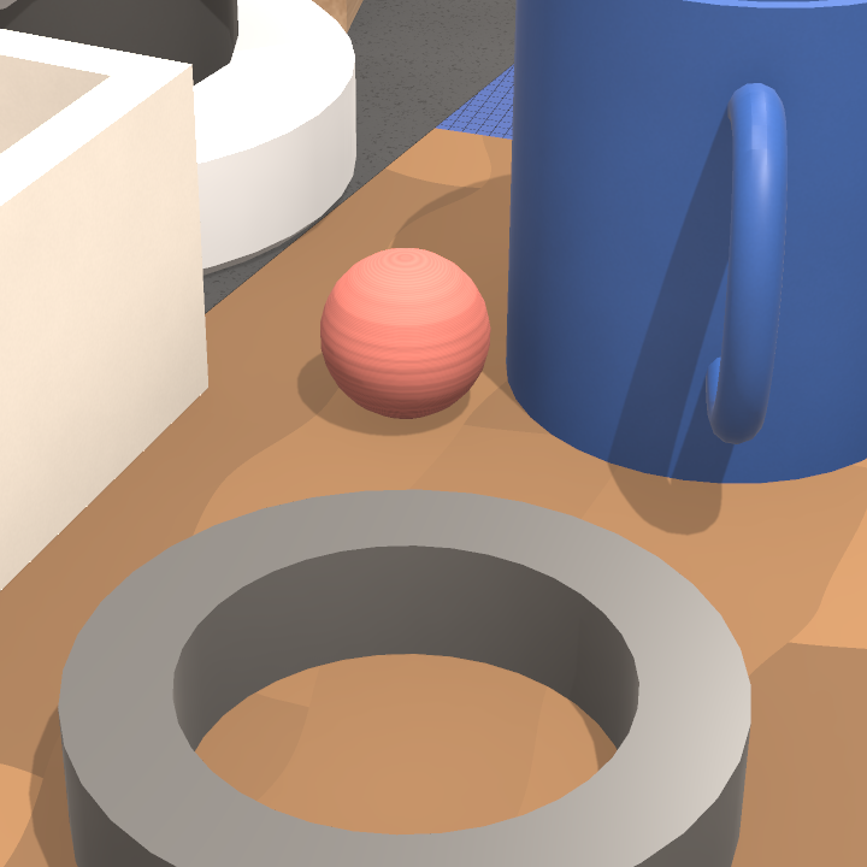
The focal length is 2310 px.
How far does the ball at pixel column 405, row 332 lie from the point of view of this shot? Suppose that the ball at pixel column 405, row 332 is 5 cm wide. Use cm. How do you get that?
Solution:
Actual size = 5.0 cm (as stated)
Opposite edges: (320, 333), (489, 333)
Size in pixels = 489 - 320 = 169 px
Distance = focal length * actual size / size in pixels = 2310 * 5.0 / 169 = 68.3 cm
